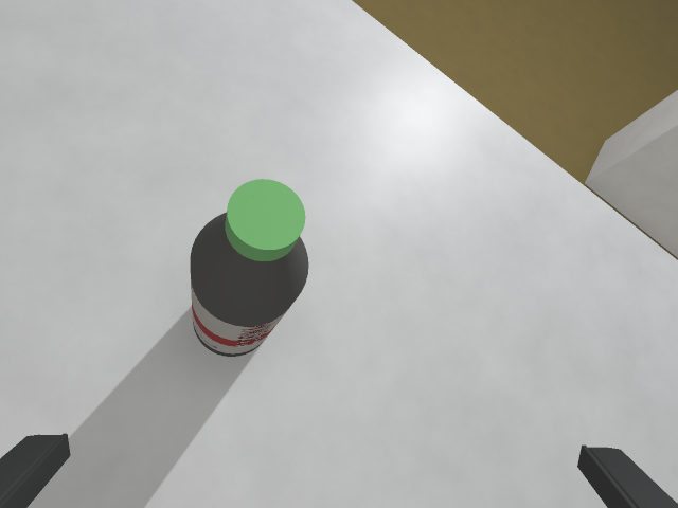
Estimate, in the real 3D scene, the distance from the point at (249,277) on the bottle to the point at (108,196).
0.209 m.
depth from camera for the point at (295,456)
0.31 m.
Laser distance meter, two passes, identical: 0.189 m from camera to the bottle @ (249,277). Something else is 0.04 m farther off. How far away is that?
0.229 m.
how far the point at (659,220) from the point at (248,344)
1.559 m.
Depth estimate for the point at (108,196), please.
0.337 m.
